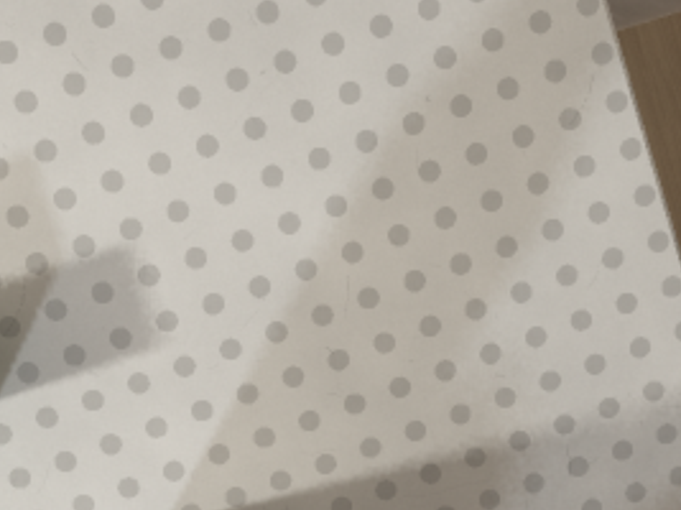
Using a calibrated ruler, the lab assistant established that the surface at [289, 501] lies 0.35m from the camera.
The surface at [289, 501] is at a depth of 0.35m.
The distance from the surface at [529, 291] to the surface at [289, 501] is 0.12m.
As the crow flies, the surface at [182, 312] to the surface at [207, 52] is 0.1m.
